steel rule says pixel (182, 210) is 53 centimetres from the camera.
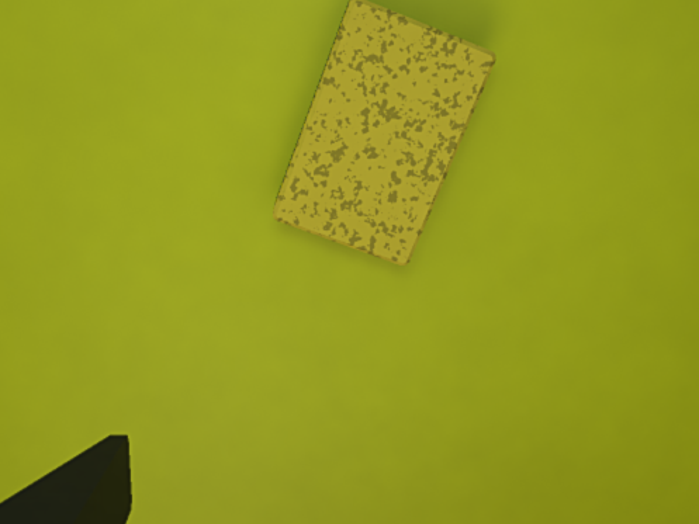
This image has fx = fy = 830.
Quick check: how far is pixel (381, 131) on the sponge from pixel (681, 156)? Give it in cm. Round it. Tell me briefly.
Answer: I get 20 centimetres.
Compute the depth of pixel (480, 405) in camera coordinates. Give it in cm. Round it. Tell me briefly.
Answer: 58 centimetres from the camera.
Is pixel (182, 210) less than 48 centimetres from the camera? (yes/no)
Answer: no
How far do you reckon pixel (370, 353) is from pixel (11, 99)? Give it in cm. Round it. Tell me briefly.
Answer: It comes to 28 centimetres.
